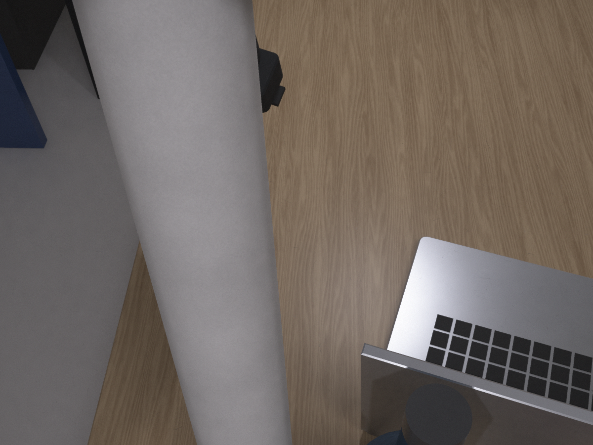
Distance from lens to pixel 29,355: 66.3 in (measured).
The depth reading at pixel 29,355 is 66.3 in.
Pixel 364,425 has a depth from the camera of 22.8 in.
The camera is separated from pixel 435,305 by 26.4 in.
